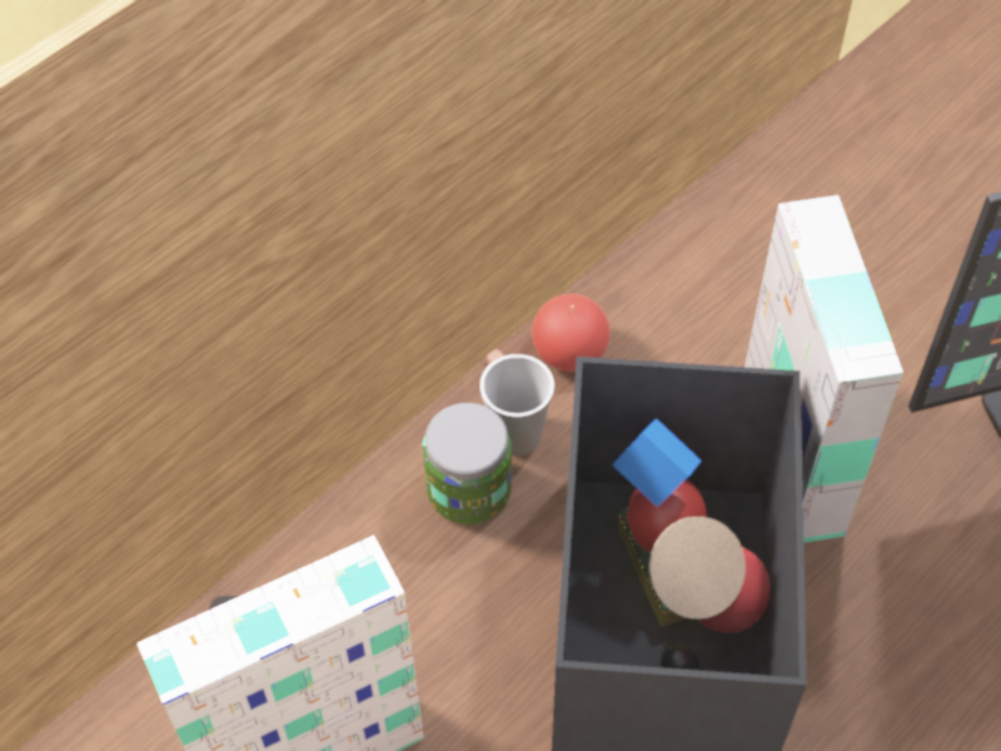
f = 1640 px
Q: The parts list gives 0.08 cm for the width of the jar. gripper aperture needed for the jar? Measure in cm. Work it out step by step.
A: 0.08 cm can't be right, so I'll go by the picture.
Distance from the camera ≈ 157.1 cm
Edge pixels: (424, 463), (511, 463)
Span in pixels = 511 - 424 = 87 px
True span = distance from the camera · span in pixels / focal length = 157.1 · 87 / 1640 = 8.3 cm
